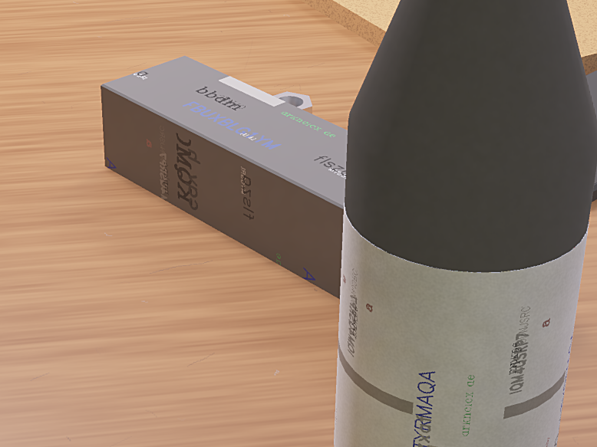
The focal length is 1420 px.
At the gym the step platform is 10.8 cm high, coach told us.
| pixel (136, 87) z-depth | 58.9 cm. |
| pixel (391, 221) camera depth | 32.7 cm. |
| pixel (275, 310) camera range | 51.7 cm. |
